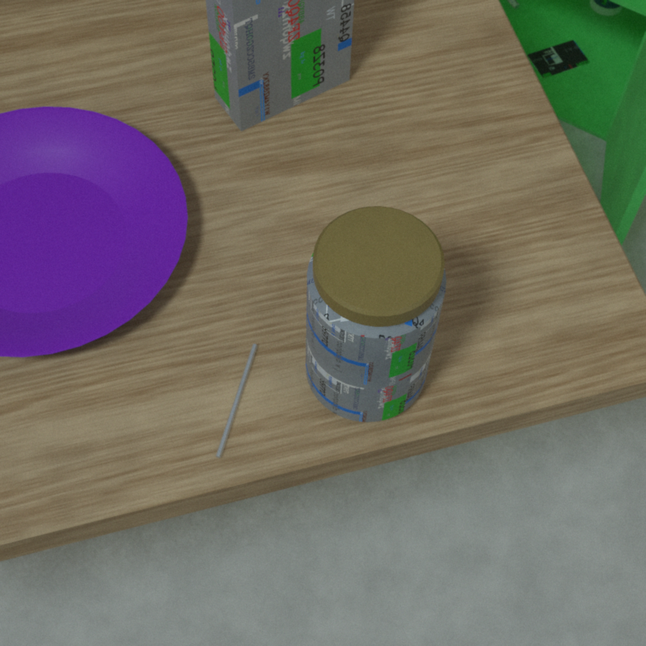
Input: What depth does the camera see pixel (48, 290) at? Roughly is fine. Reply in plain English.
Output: Approximately 72 cm.
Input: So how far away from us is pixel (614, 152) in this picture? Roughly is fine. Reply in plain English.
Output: Approximately 154 cm.
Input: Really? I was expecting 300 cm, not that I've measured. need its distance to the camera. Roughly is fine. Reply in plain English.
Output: 154 cm.
